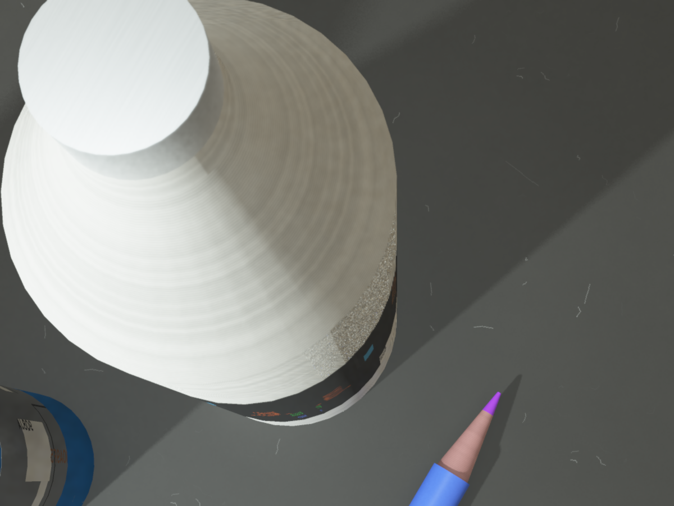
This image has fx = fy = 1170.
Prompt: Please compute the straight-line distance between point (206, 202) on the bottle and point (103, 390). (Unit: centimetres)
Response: 29.4 cm

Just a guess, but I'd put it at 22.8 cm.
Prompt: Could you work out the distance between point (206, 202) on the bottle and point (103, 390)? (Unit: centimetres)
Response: 29.4 cm

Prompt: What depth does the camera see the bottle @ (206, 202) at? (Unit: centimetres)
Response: 20.9 cm

